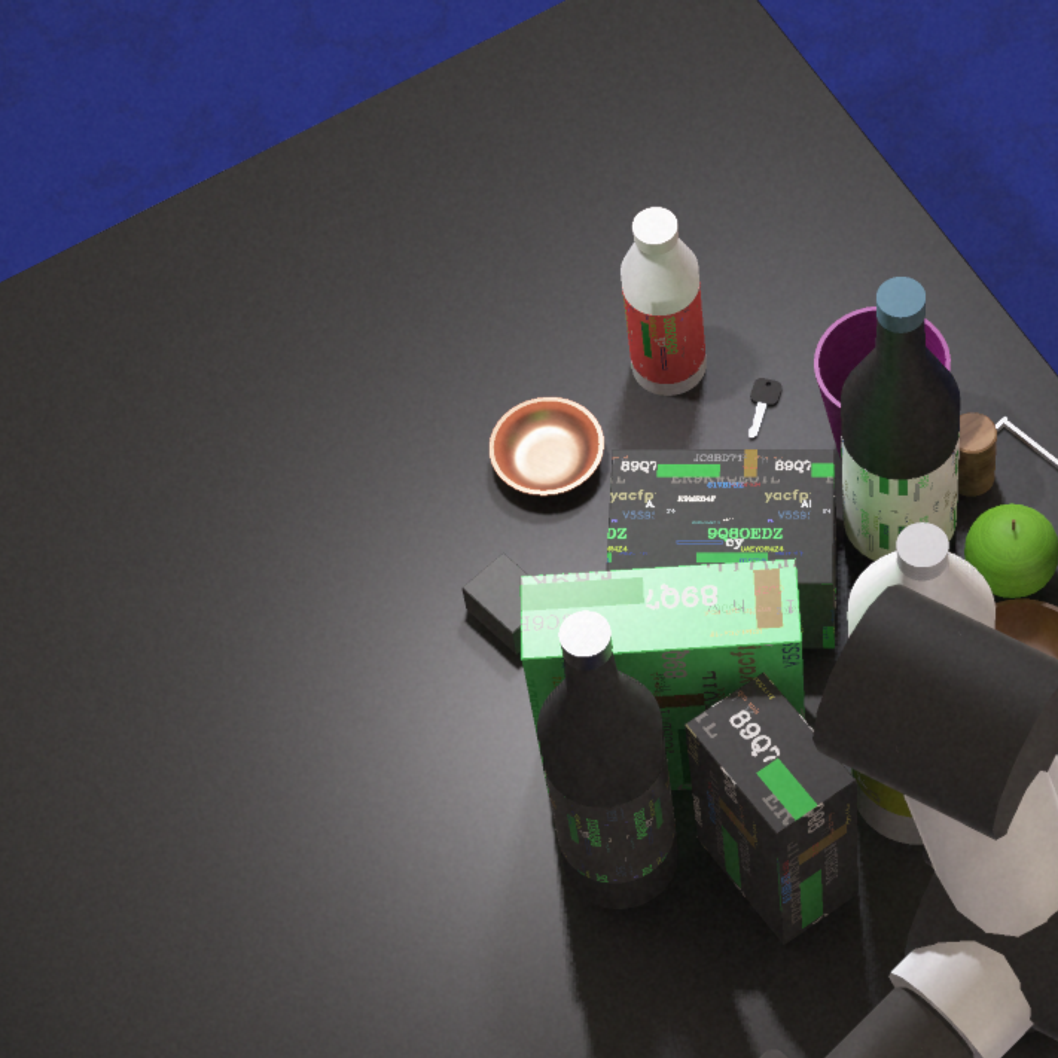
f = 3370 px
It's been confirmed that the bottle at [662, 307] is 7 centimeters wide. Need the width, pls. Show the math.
True size = 7.0 cm, as given
Answer: 7.0 cm
